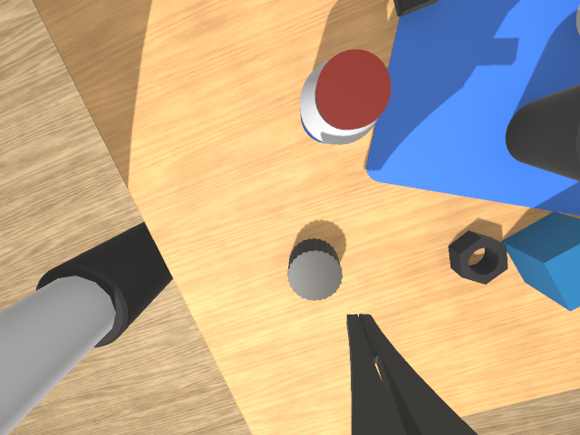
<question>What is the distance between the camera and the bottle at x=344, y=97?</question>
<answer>0.12 m</answer>
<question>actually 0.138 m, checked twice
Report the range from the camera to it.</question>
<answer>0.138 m</answer>
